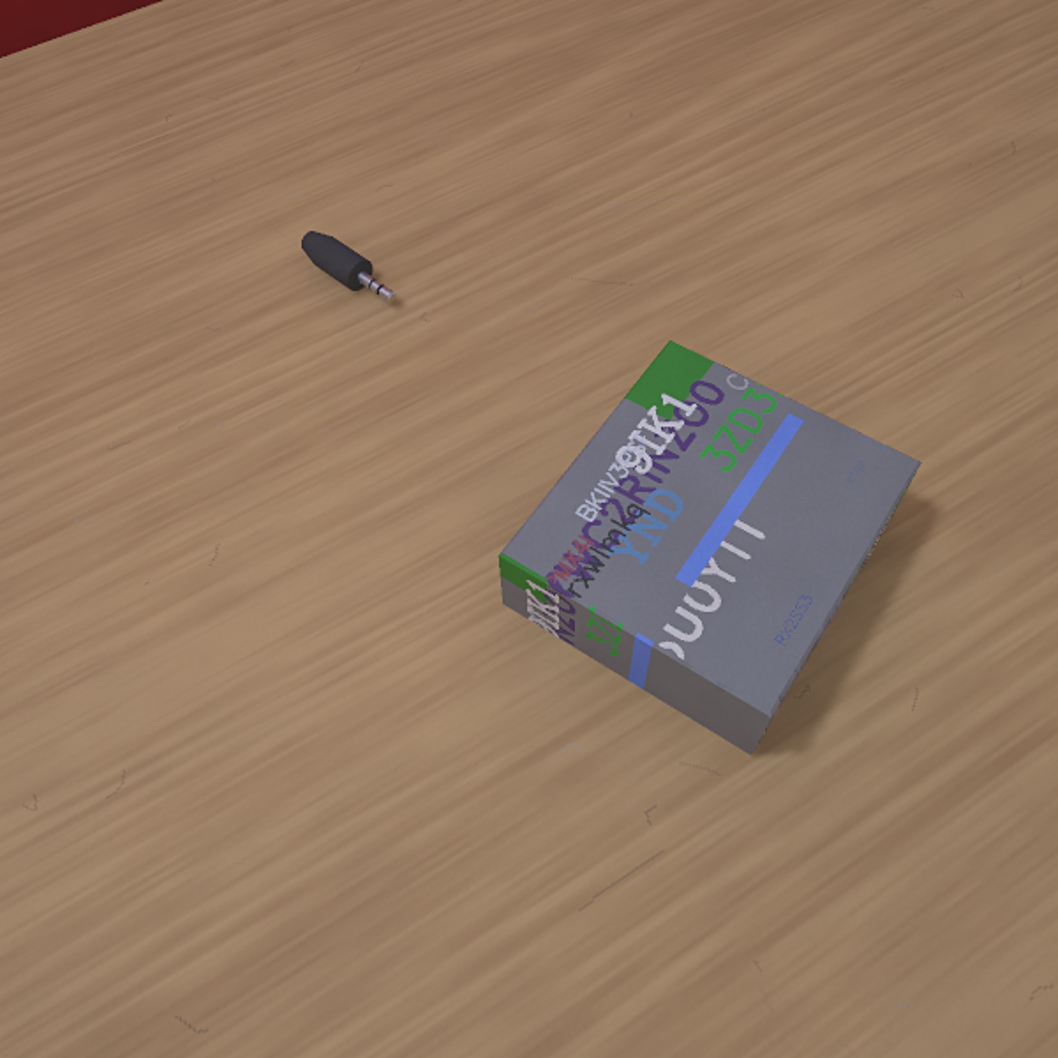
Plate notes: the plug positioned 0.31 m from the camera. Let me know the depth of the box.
approx. 0.239 m

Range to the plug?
0.31 m

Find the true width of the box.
approx. 0.07 m

